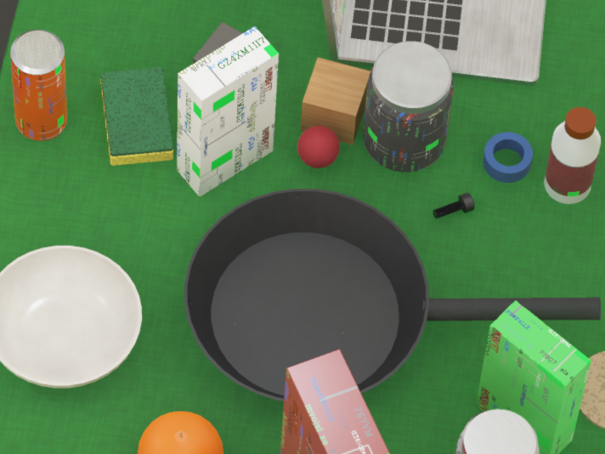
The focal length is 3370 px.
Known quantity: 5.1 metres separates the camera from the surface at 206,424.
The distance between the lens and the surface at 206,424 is 5.1 metres.
